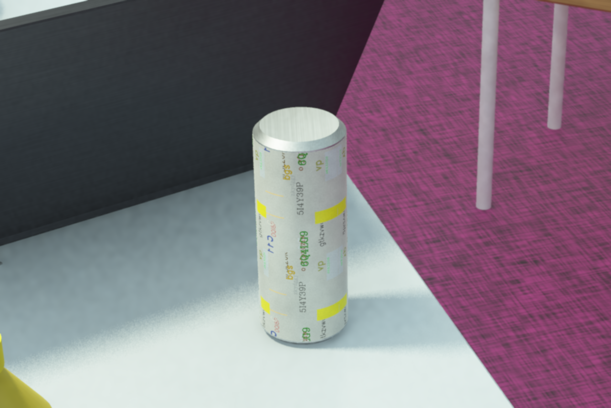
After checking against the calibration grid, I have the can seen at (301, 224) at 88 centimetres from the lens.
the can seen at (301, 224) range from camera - 88 centimetres
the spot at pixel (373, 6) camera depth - 102 centimetres
